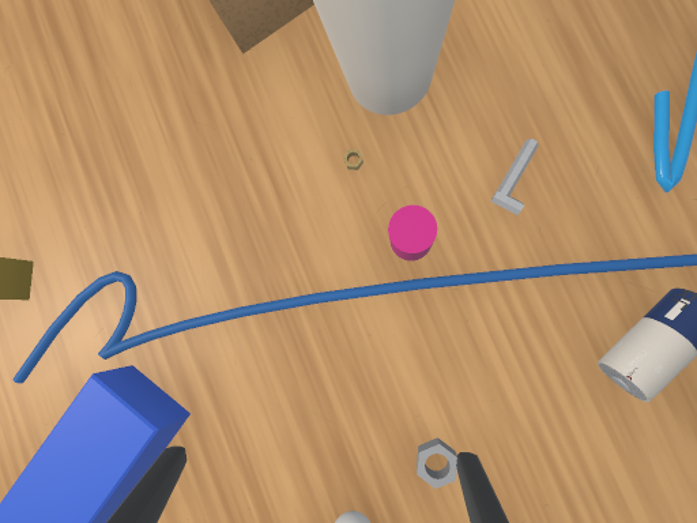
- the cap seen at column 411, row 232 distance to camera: 18.6 cm
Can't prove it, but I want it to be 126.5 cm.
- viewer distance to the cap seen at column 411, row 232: 18.6 cm
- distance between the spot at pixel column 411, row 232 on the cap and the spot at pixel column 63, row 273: 21 cm
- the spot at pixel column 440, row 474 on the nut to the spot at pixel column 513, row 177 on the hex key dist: 15.8 cm
